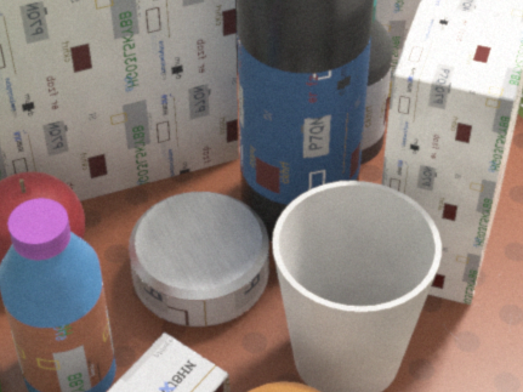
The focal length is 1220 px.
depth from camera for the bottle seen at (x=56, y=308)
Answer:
approx. 62.8 centimetres
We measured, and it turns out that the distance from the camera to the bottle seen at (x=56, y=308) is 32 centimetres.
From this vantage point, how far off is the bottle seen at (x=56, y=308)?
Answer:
32 centimetres
